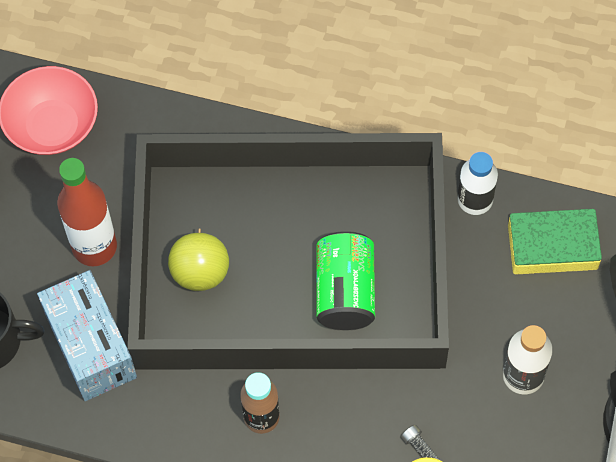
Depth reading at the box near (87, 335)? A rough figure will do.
2.3 m
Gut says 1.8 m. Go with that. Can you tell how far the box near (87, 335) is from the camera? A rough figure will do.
2.3 m
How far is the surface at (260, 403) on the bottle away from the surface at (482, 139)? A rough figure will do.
1.1 m
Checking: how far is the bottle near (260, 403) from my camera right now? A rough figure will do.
2.3 m
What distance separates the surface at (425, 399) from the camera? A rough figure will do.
2.4 m
